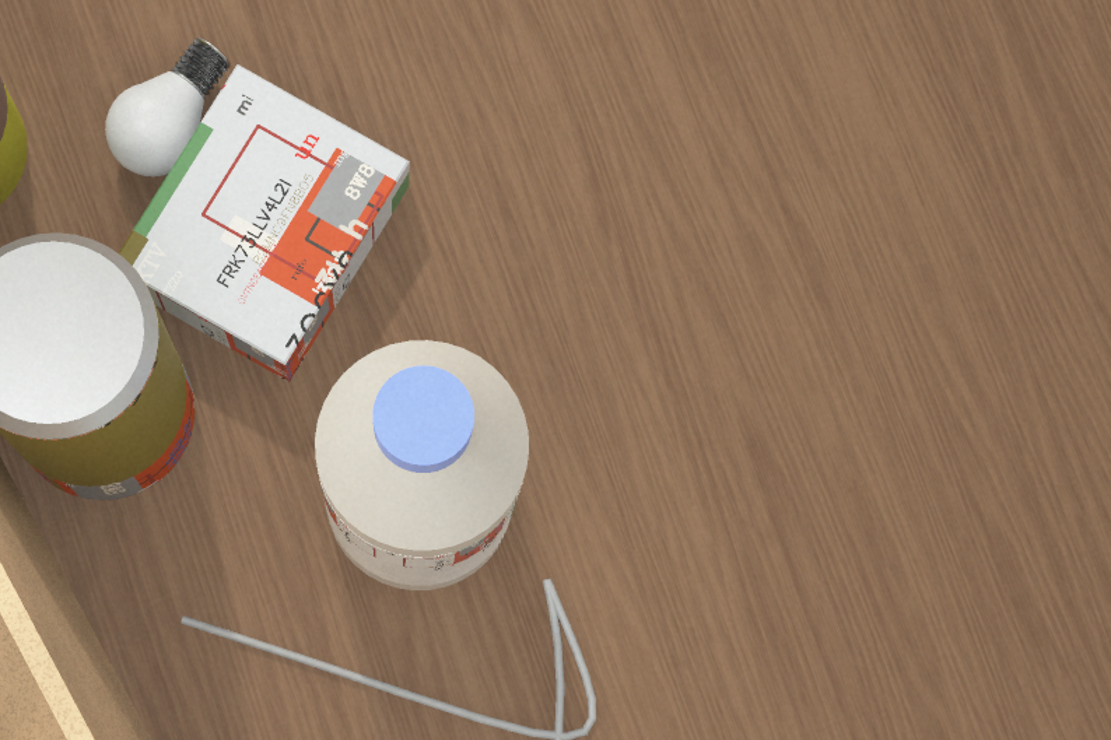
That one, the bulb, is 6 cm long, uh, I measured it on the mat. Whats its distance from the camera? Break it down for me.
True span = 6.0 cm, as given
Endpoints: (123, 165), (202, 39)
Span in the image = sqrt((202 - 123)**2 + (165 - 39)**2) = 149 px
Focal length ~ 2050 px
Depth = focal length * true span / span in the image = 2050 * 6.0 / 149 = 82.6 cm
